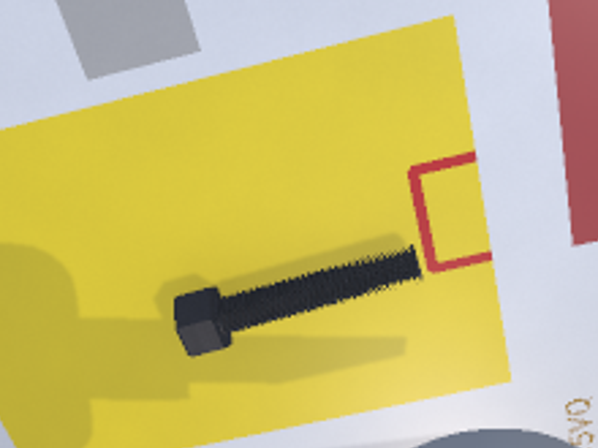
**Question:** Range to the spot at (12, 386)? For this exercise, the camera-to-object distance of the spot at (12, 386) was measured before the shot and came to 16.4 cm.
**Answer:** 16.4 cm

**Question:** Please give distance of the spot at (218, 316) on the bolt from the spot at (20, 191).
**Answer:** Roughly 4.5 cm

